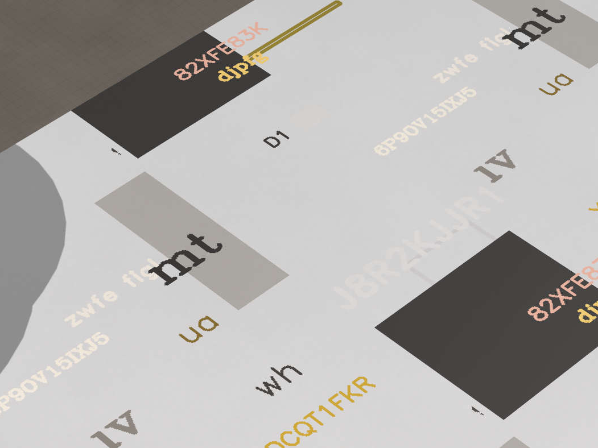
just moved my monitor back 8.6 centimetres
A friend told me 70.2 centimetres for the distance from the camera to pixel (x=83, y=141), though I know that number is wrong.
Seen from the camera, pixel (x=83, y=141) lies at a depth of 47.6 centimetres.
